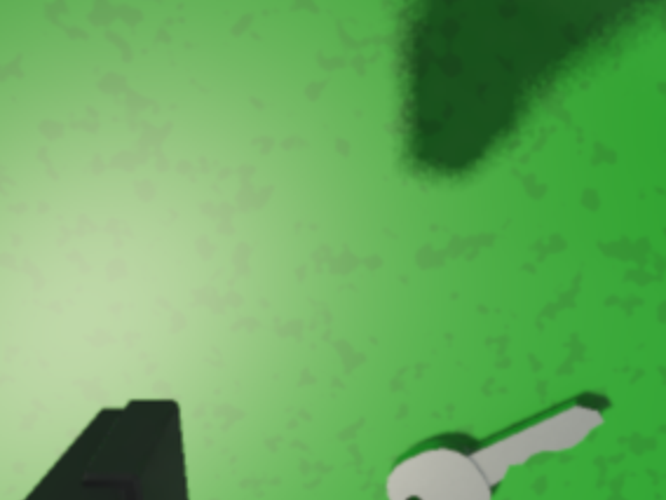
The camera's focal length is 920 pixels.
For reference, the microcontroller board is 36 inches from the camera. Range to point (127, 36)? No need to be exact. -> 6 inches
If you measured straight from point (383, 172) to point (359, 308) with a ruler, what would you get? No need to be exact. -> 1 inch
